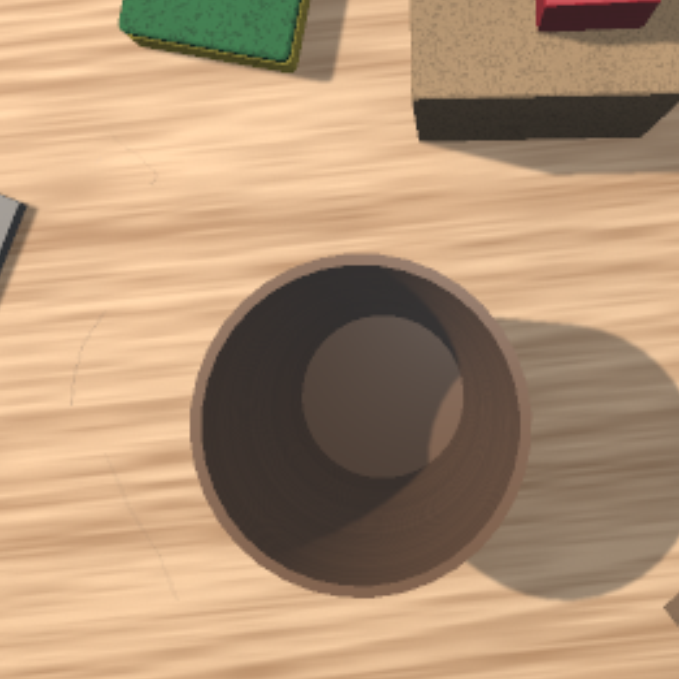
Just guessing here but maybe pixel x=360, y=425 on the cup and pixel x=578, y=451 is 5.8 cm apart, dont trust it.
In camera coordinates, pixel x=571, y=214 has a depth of 39.8 cm.
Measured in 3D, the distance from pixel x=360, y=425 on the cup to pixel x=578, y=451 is 7.7 cm.
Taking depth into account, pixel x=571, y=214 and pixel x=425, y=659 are 16.4 cm apart.
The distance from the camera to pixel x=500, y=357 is 30.4 cm.
